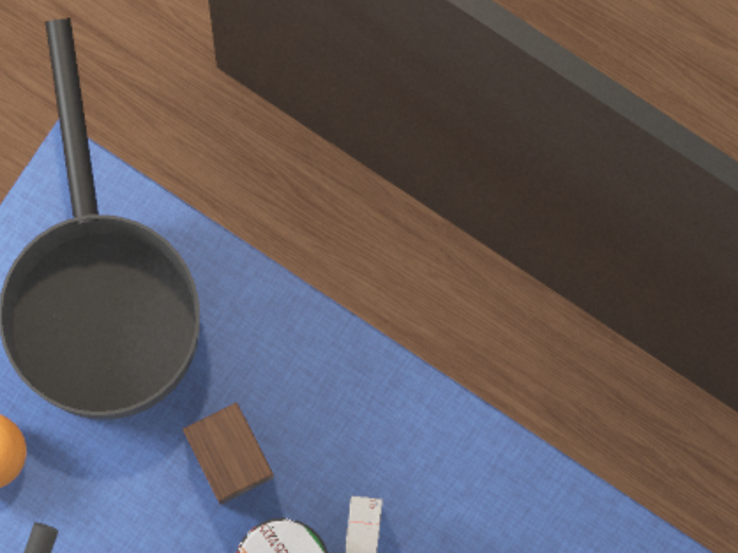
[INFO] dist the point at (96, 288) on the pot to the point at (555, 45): 1.6 feet
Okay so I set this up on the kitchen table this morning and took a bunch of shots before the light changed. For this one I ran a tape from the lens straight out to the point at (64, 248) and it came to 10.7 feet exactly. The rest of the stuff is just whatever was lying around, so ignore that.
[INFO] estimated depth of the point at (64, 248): 10.7 feet
